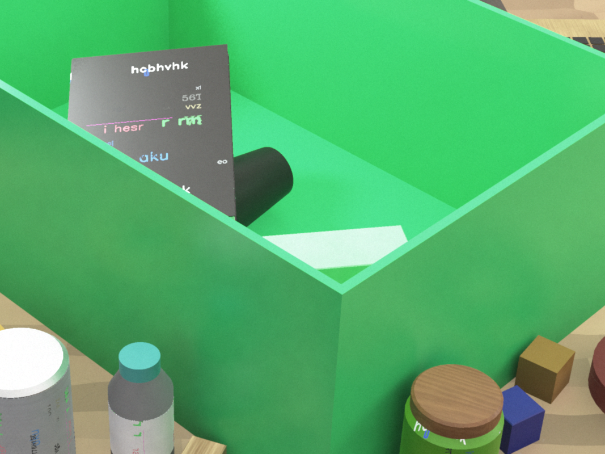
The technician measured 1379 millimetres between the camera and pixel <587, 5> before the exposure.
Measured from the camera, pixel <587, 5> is 1379 millimetres away.
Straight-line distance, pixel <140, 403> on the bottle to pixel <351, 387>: 129 millimetres.
